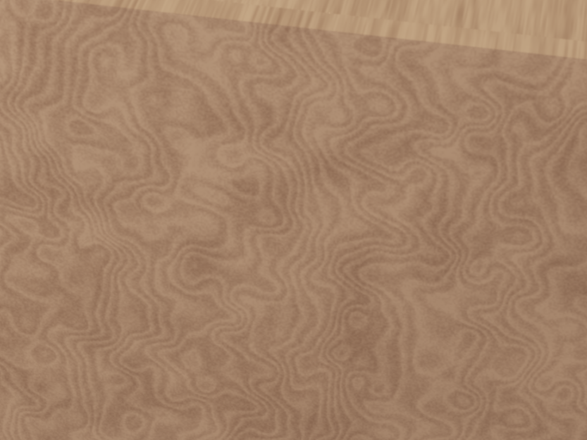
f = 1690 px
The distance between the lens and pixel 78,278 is 62.7 cm.
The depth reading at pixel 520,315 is 59.8 cm.
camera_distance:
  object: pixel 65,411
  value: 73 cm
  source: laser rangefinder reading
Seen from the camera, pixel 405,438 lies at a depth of 70.2 cm.
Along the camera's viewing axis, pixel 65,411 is 73 cm out.
